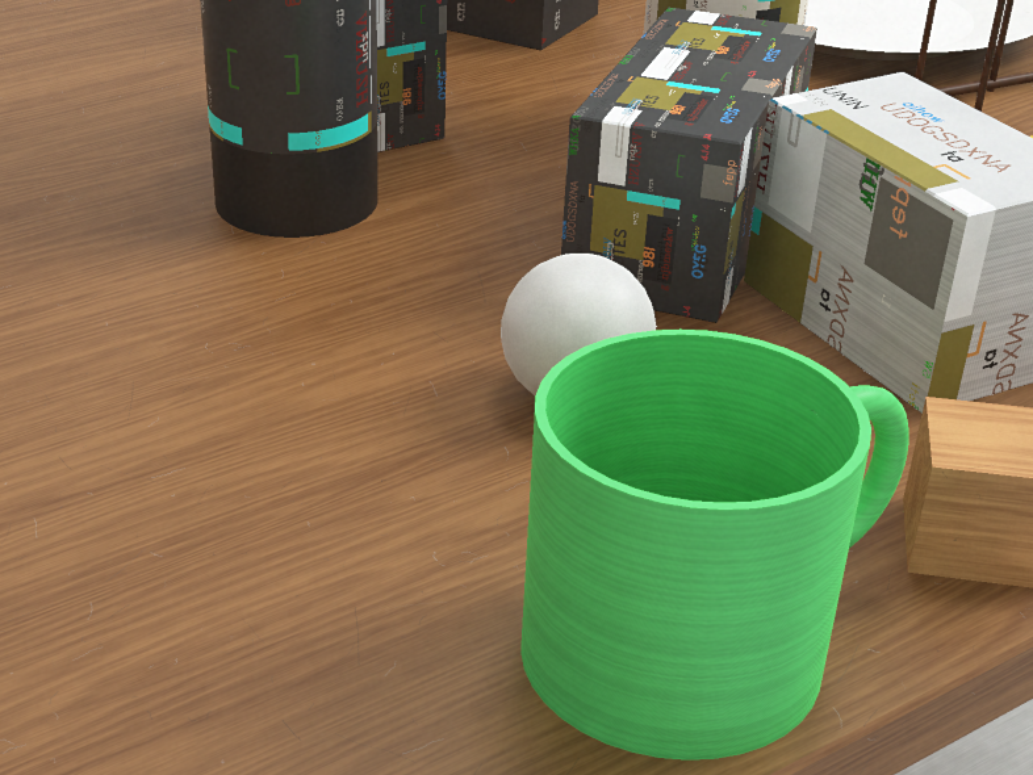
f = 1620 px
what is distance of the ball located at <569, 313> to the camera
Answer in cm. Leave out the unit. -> 57.3
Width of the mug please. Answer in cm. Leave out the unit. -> 9
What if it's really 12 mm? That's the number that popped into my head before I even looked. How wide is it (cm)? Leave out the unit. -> 9
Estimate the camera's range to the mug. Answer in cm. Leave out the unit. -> 42.3
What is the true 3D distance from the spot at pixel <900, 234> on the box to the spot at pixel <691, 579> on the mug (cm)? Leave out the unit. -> 23.1
